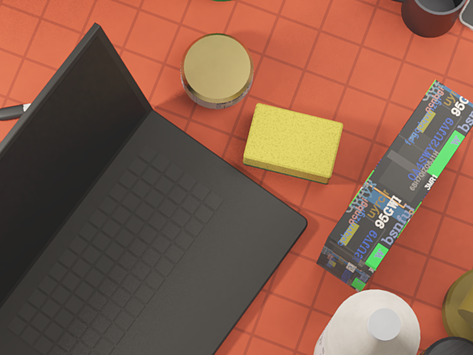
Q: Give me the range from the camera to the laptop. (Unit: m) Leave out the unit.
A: 1.72
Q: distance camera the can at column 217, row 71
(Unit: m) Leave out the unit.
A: 1.74
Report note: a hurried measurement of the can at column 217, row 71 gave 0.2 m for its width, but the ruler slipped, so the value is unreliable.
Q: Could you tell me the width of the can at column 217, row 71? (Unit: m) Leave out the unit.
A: 0.08
